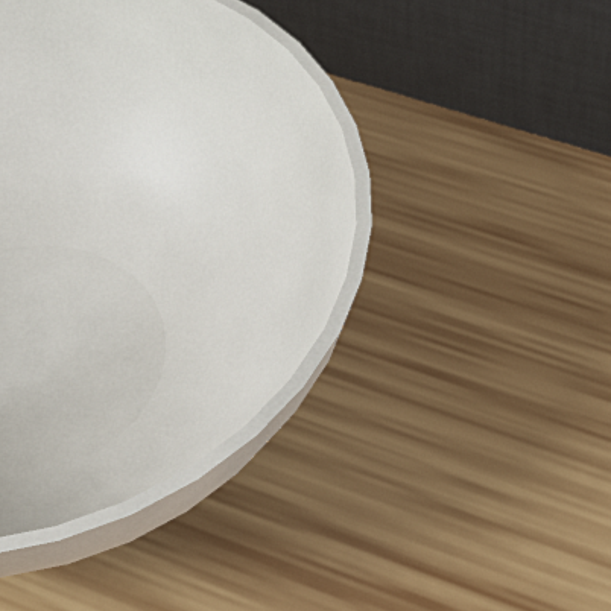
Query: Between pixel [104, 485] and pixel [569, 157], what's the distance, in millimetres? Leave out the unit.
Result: 133
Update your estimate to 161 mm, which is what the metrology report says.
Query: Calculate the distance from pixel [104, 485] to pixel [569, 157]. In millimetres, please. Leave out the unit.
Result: 161
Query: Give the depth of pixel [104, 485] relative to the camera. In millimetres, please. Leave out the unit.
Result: 499
